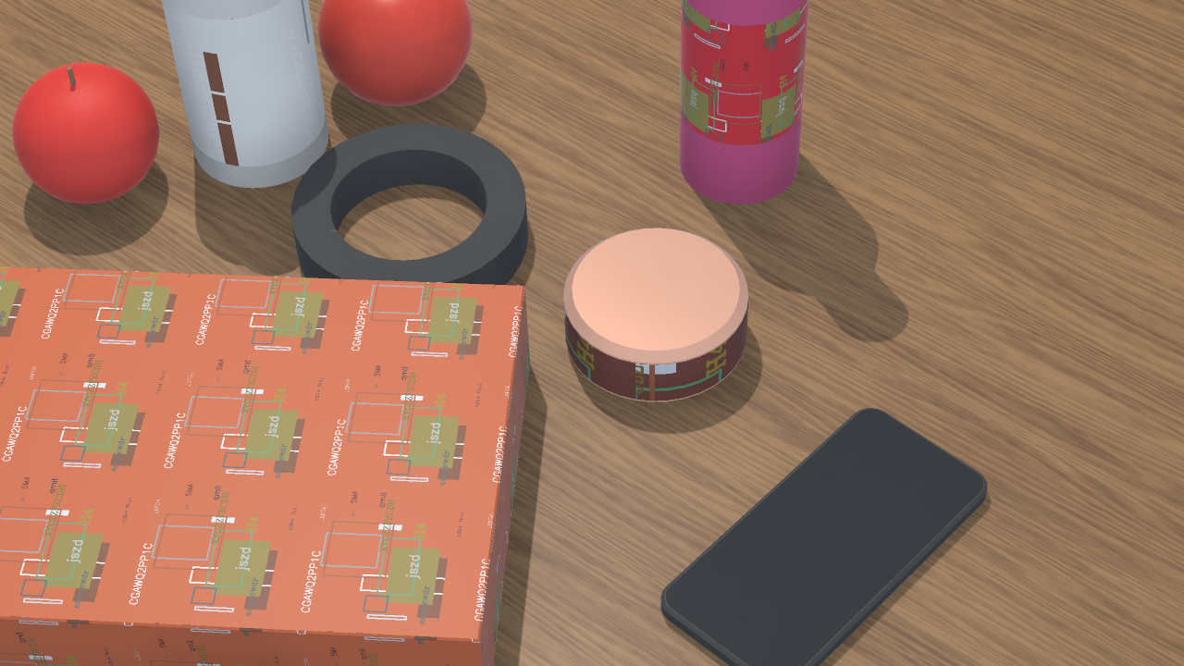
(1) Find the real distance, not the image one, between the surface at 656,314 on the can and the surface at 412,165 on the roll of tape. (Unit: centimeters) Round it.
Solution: 17 cm
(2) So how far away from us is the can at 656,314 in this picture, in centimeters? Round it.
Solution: 101 cm
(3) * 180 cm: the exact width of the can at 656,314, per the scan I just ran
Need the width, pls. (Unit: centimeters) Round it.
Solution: About 8 cm, going by the photo. Is 180 cm a typo?
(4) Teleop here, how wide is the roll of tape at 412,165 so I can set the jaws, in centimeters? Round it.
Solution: 11 cm
